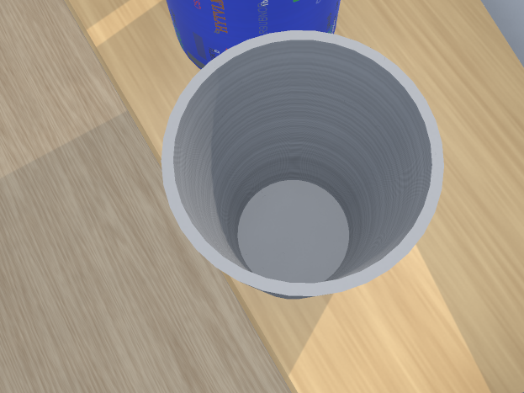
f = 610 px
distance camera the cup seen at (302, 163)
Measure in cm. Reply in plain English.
Estimated at 23.4 cm.
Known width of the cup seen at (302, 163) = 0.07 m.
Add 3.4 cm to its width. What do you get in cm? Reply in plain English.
It works out to 10.4 cm.
